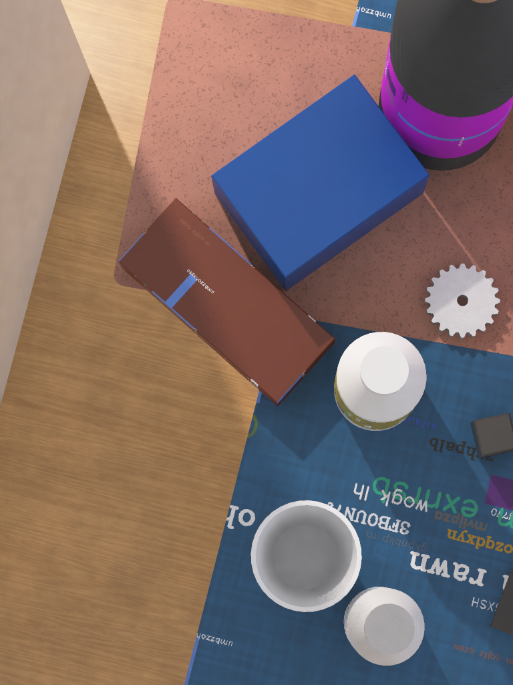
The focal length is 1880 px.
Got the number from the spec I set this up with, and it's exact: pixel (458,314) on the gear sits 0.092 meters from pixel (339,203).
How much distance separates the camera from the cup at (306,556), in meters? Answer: 0.99 meters.
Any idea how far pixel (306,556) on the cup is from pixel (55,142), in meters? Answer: 0.637 meters.
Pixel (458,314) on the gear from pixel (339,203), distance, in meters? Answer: 0.092 meters.
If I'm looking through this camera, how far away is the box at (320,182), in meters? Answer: 0.968 meters.
